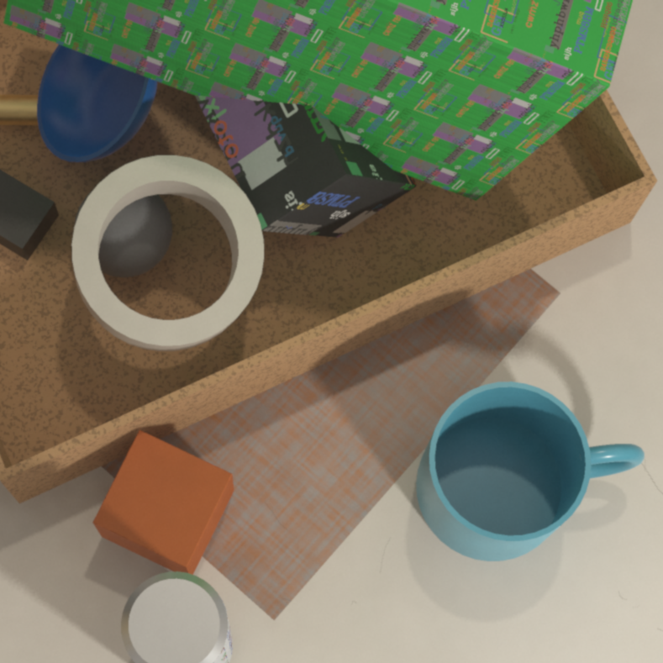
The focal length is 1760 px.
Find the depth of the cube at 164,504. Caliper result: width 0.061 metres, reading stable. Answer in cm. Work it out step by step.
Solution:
Real size = 6.1 cm, as given
Endpoints: (114, 479), (214, 528)
Size in the image = √((214 − 114)² + (528 − 479)²) = 111 px
Distance from the camera = focal length × real size / size in the image = 1760 × 6.1 / 111 = 96.7 cm
